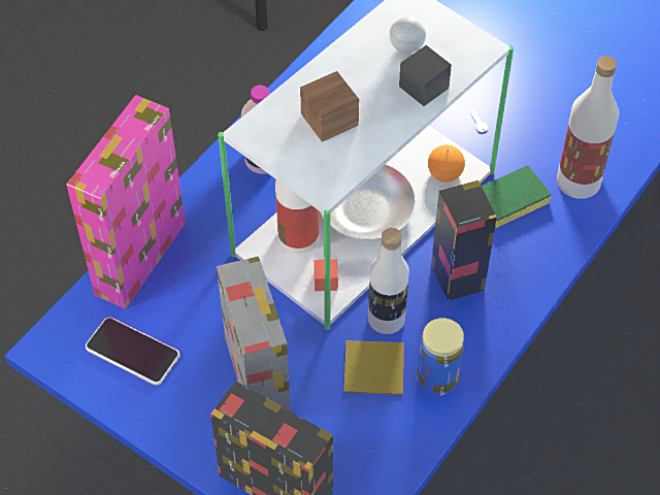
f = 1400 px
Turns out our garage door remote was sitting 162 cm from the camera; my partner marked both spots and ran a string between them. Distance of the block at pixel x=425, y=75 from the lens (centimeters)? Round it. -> 206
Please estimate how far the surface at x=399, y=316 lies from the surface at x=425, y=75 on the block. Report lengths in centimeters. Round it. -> 39
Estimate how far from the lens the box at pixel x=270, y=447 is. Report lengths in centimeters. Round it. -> 191
